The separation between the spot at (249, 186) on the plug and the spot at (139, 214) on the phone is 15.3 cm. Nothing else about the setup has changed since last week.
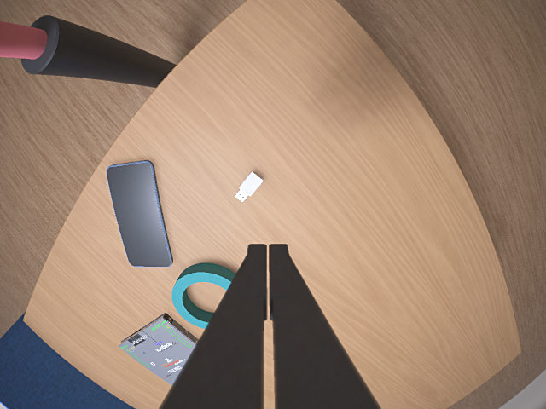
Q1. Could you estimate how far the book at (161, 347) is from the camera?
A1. about 40.8 cm

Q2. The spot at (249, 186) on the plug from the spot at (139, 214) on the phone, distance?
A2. 15.3 cm

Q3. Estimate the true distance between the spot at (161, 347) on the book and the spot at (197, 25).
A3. about 101.9 cm

